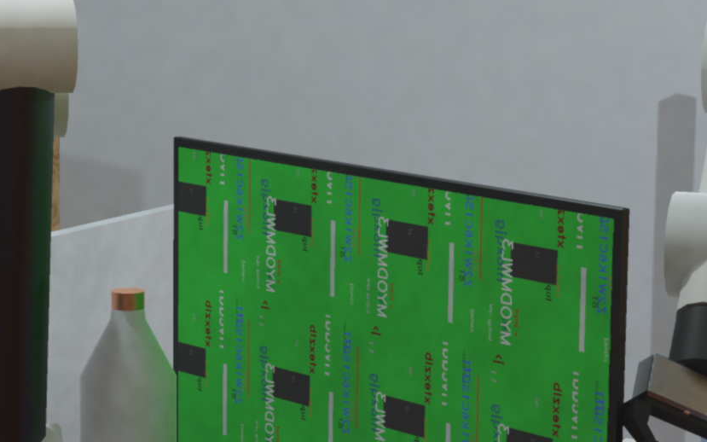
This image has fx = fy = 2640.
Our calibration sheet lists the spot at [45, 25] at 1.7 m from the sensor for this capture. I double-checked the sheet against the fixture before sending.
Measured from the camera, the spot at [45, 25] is 1.7 m away.
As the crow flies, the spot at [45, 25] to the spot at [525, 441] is 0.41 m.
